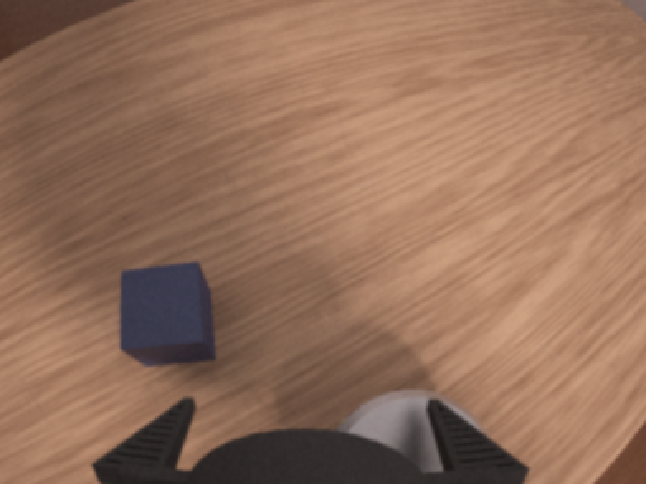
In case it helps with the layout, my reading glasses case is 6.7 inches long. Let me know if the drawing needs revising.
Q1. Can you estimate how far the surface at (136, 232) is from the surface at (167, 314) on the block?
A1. about 3.4 inches

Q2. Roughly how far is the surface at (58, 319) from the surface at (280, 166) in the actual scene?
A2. about 6.7 inches

